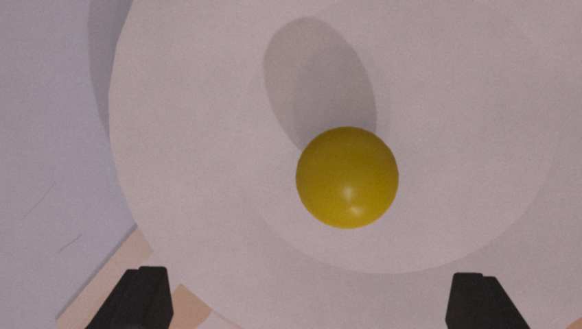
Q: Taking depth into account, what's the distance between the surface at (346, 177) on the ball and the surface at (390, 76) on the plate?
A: About 0.048 metres
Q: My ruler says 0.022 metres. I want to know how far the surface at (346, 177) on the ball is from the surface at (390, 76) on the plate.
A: 0.022 metres
